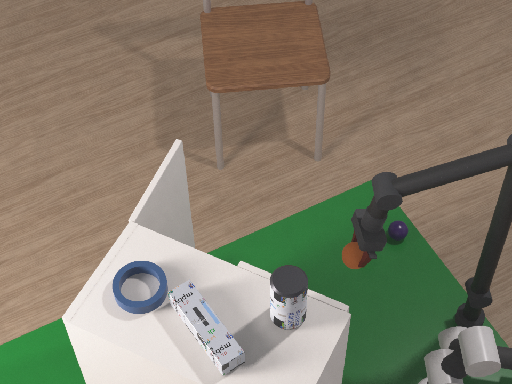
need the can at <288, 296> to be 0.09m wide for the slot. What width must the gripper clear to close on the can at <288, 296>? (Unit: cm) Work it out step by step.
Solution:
Depth ≈ 161.2 cm
Edges: (270, 297), (306, 297)
Size in pixels = 306 − 270 = 36 px
Focal length ≈ 930 px
Physical size = depth × size in pixels ÷ focal length = 161.2 × 36 ÷ 930 = 6.2 cm
